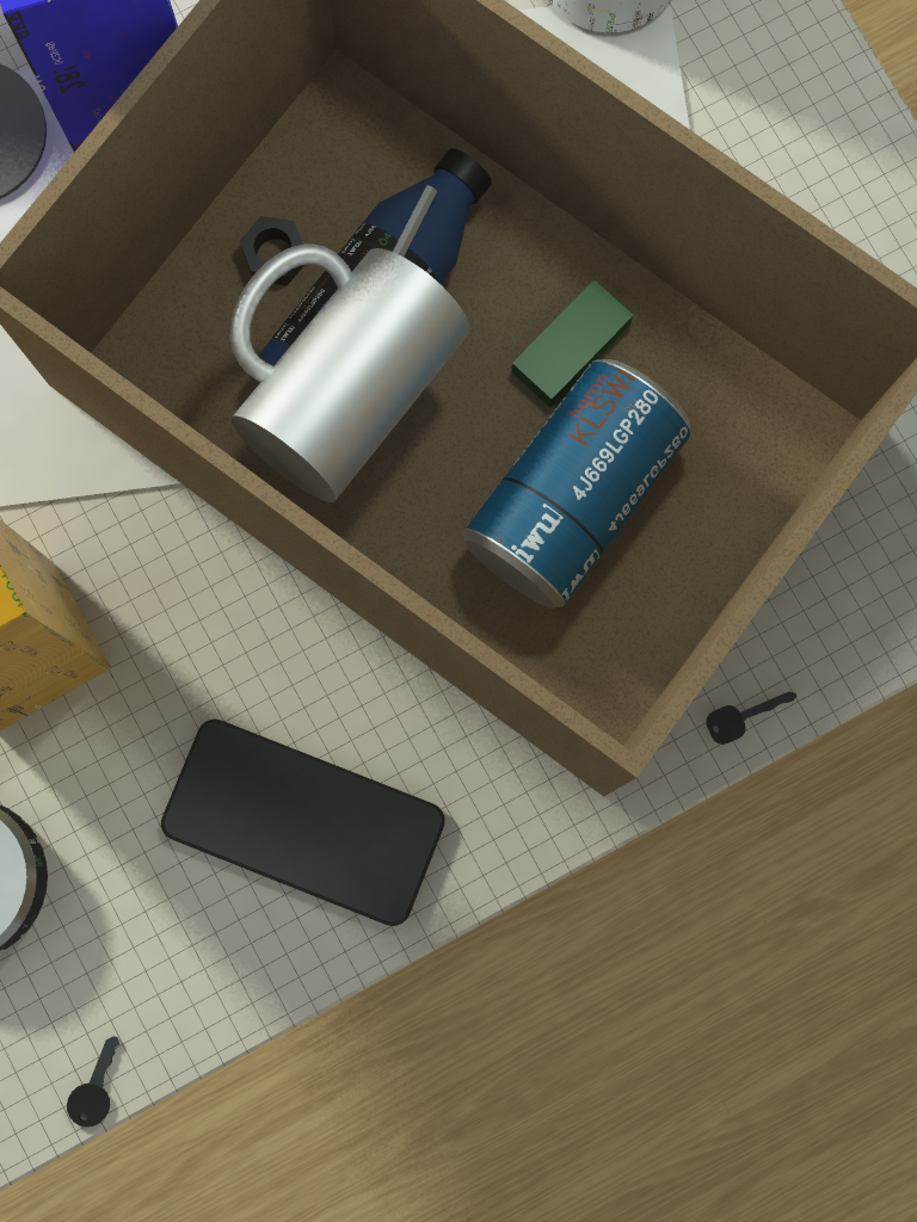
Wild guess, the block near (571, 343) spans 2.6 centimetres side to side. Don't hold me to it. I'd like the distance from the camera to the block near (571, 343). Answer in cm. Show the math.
Real size ≈ 3.0 cm
Endpoints: (552, 323), (591, 362)
Size in pixels = sqrt((591 - 552)^2 + (362 - 323)^2) = 55 px
Focal length ≈ 1780 px
Depth = focal length * real size / size in pixels = 1780 * 3.0 / 55 = 97.1 cm
